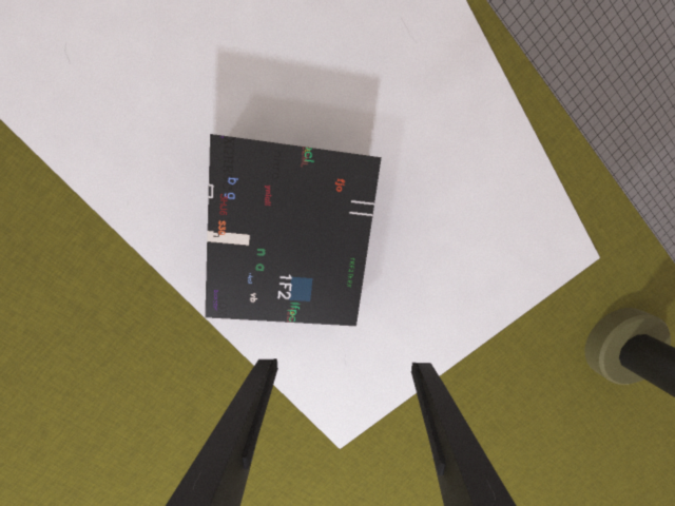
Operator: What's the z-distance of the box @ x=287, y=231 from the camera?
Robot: The camera is 252 millimeters from the box @ x=287, y=231.
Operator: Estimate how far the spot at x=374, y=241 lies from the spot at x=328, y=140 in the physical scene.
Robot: Roughly 105 millimeters in a straight line.
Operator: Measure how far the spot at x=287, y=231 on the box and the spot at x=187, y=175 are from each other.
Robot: Just about 110 millimeters.
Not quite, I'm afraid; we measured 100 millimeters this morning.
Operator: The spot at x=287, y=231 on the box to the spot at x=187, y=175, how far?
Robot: I get 100 millimeters.
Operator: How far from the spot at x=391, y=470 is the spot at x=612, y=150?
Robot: Straight line: 1269 millimeters.
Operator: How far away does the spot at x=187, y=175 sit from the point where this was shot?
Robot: That's 255 millimeters.
